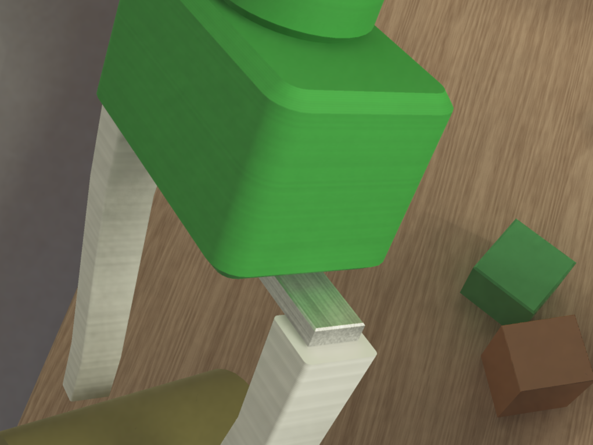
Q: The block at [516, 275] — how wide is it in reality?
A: 1.8 inches or so.
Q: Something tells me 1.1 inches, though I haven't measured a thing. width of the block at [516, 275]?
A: 1.8 inches, roughly.
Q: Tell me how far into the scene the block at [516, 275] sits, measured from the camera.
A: Its depth is about 24.7 inches.
